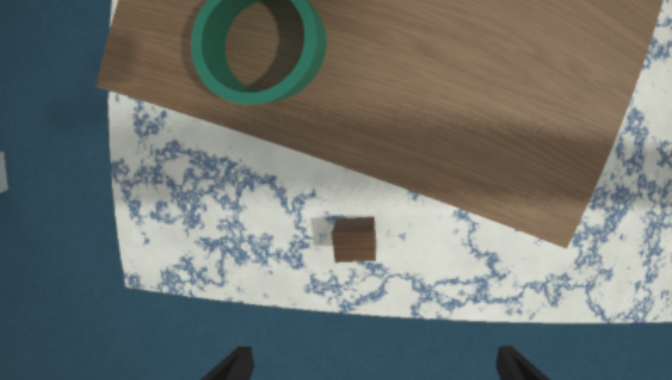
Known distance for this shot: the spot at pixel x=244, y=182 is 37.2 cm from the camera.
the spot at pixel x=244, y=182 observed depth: 37.2 cm
